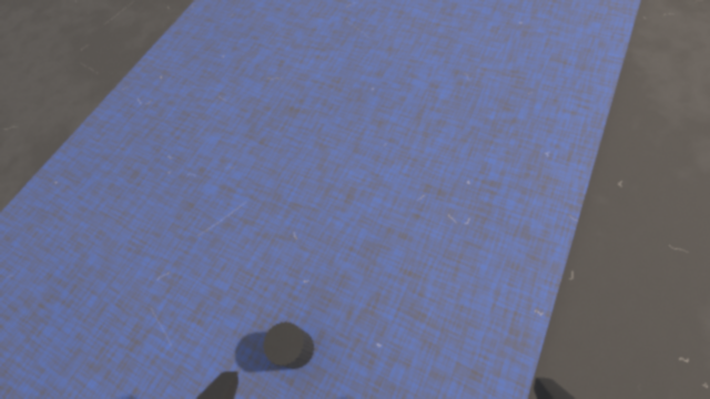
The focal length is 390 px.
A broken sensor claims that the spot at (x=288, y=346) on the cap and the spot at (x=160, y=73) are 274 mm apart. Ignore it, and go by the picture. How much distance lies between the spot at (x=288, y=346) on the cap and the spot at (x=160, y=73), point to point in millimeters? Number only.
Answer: 243
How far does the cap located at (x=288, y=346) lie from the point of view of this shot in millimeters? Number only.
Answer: 182
